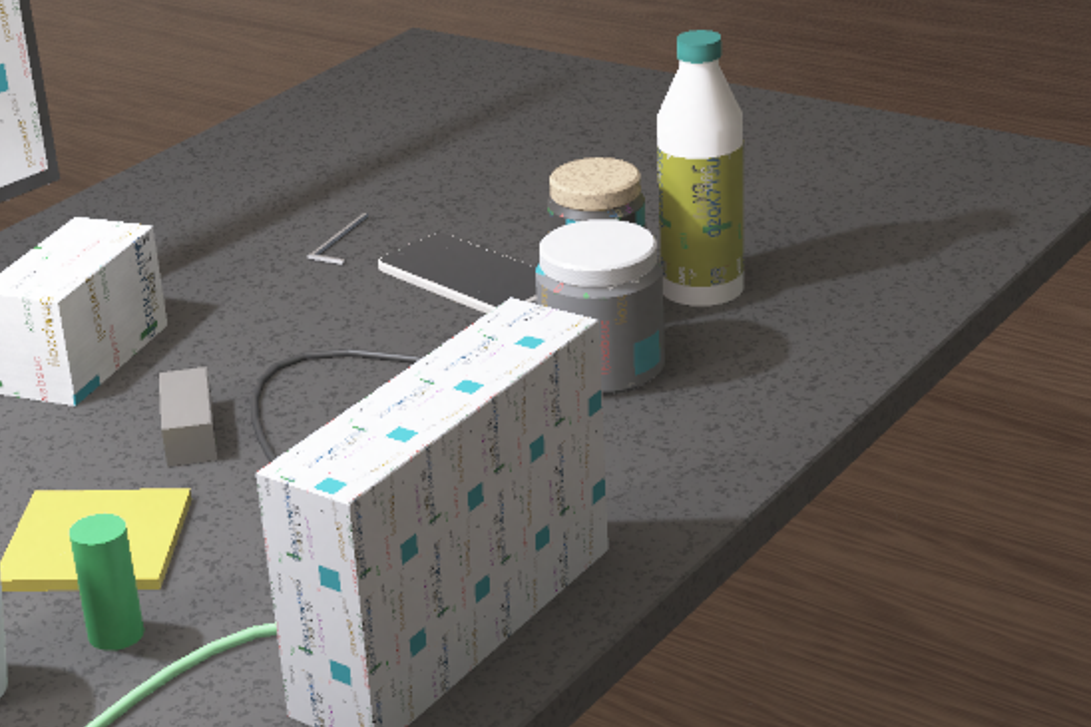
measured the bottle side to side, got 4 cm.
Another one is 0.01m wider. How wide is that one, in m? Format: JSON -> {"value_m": 0.05}
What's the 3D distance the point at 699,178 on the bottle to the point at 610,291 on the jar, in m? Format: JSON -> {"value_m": 0.1}
